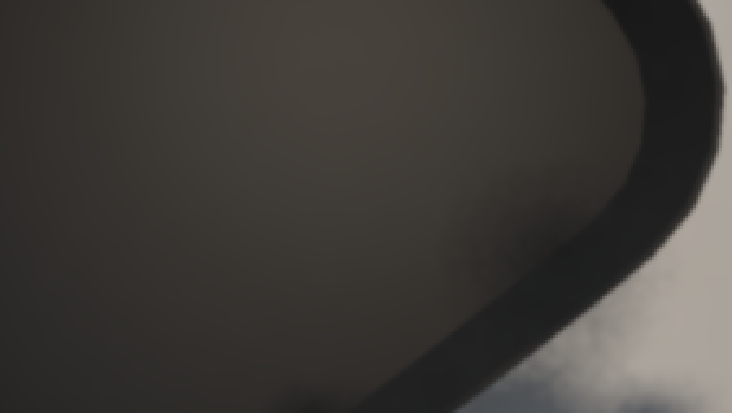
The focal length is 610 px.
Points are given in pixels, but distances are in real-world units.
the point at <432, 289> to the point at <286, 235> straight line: 5.1cm
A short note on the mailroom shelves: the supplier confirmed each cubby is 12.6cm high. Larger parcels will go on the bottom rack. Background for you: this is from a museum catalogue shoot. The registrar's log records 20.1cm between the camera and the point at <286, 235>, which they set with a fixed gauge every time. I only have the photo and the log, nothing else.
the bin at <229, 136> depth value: 20cm
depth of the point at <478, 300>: 19.6cm
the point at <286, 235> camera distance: 20.1cm
